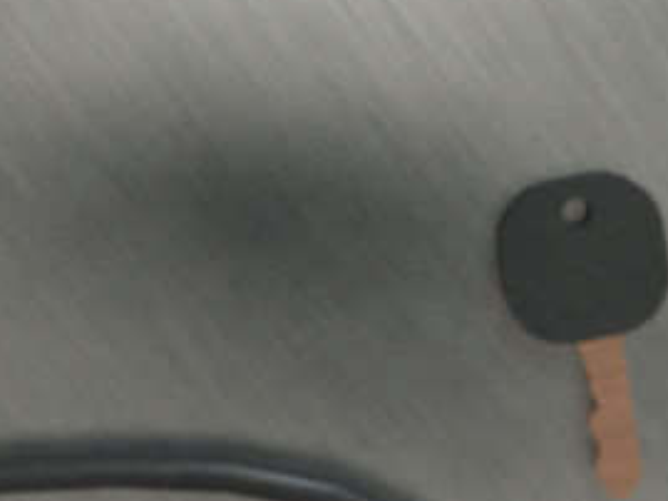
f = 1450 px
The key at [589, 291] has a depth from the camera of 19.9 cm.
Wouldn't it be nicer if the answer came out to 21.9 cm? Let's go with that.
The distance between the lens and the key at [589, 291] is 19.9 cm.
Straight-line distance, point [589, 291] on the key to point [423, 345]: 2.4 cm.
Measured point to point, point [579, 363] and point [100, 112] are 7.5 cm apart.
